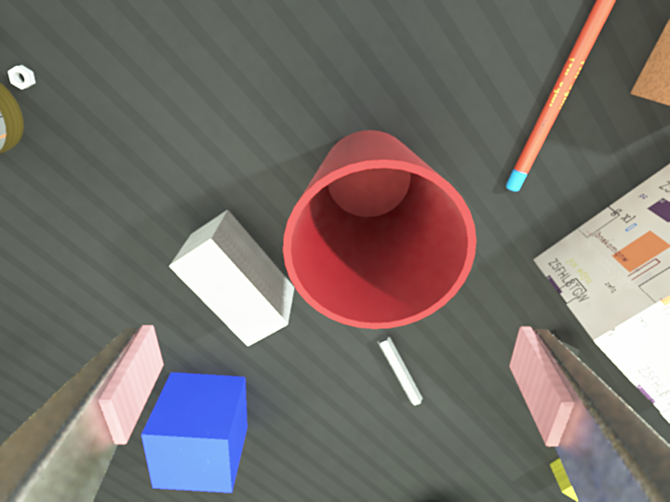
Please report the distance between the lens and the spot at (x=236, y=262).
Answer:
24.9 centimeters.
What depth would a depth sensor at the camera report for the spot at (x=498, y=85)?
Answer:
23.5 centimeters.
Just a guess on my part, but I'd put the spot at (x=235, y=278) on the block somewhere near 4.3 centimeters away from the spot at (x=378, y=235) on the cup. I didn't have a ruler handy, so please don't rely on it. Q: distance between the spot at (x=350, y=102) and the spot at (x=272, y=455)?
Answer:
29.9 centimeters.
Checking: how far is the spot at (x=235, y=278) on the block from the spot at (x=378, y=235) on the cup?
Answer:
8.4 centimeters.
